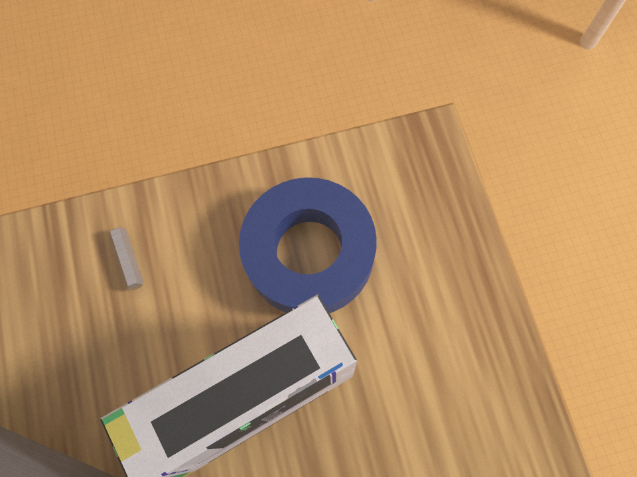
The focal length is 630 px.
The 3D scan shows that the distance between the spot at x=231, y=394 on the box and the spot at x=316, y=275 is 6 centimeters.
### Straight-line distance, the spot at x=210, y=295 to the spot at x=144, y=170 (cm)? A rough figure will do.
58 centimeters

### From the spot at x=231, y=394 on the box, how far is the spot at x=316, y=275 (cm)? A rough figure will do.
6 centimeters

